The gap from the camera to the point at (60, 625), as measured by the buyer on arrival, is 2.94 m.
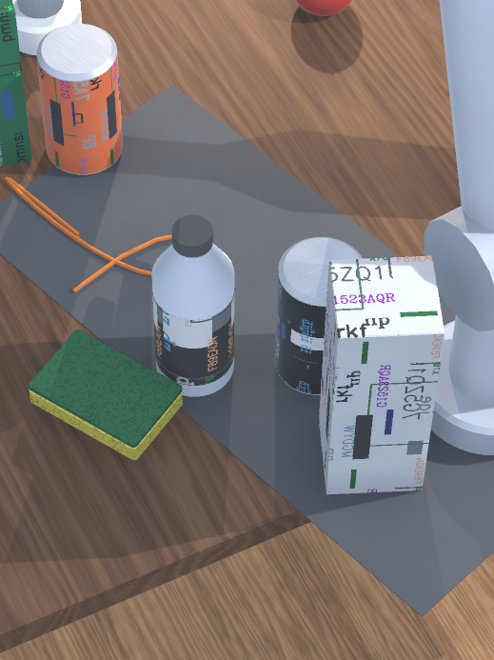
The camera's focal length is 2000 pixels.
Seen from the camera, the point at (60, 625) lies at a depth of 2.94 m.
